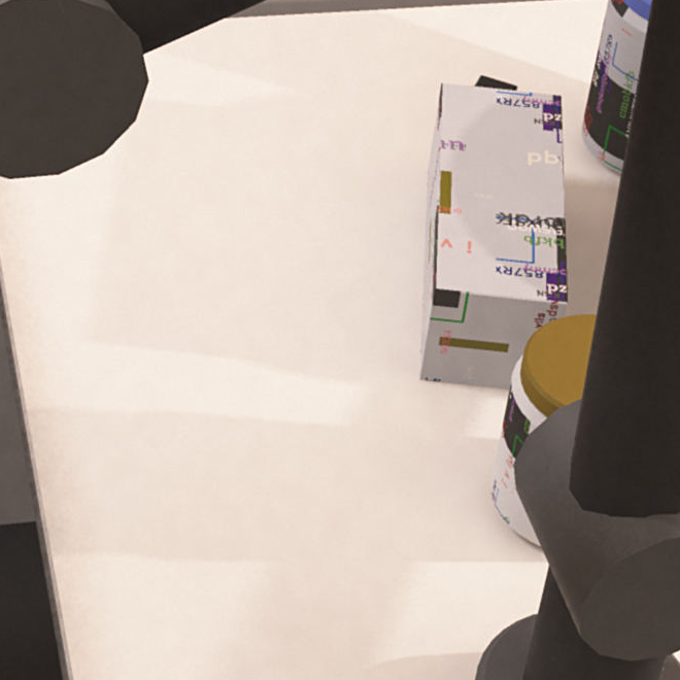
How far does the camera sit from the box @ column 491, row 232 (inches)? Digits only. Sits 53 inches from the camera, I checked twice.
53
